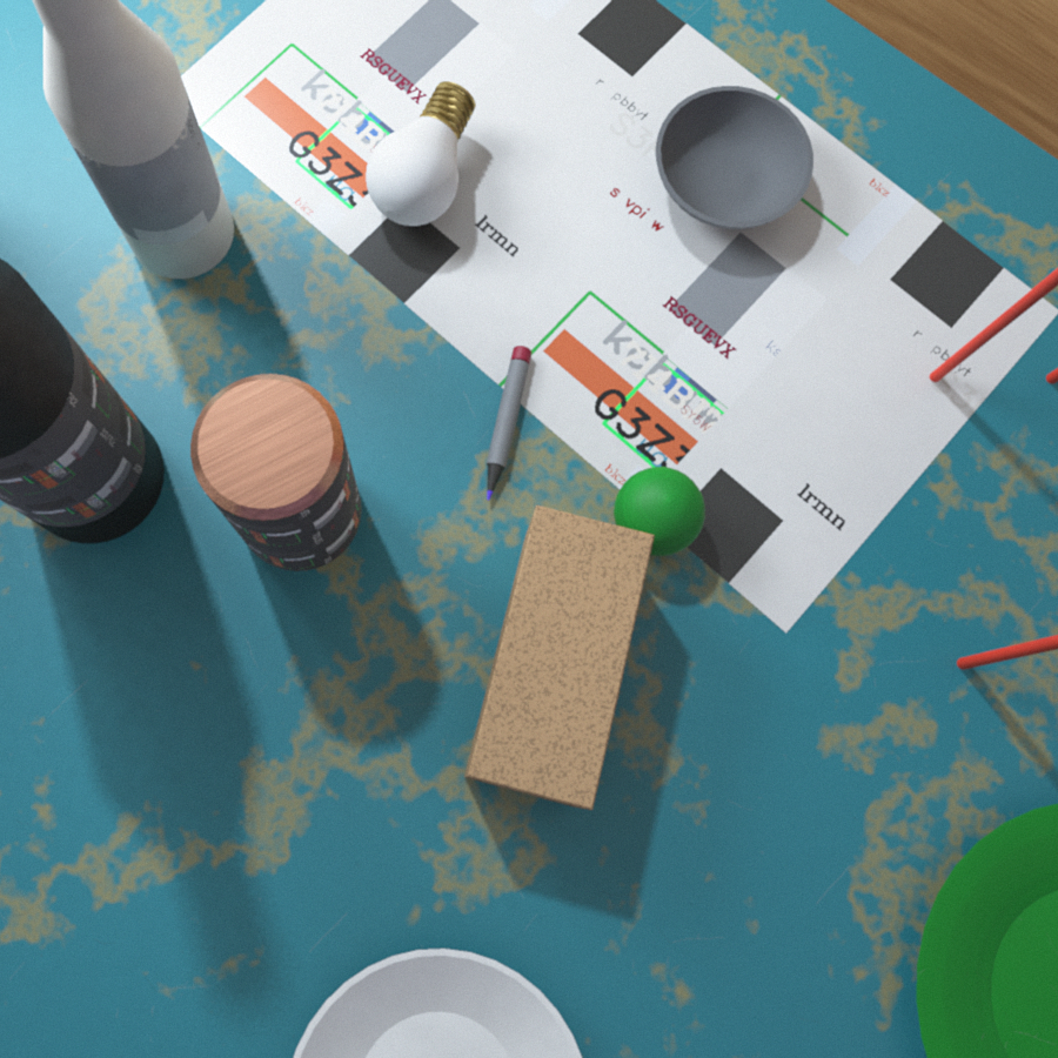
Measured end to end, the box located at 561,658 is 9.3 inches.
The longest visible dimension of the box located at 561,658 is 9.3 inches.
